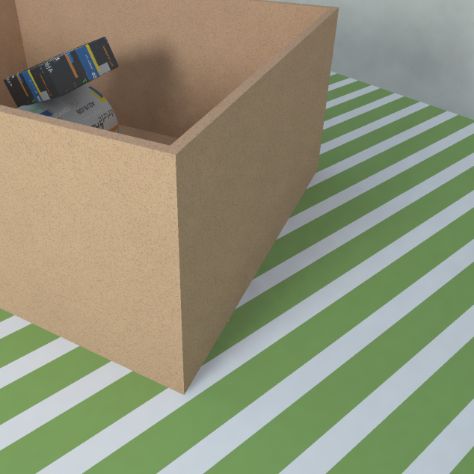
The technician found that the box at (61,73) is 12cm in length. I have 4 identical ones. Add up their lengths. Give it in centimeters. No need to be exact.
48cm
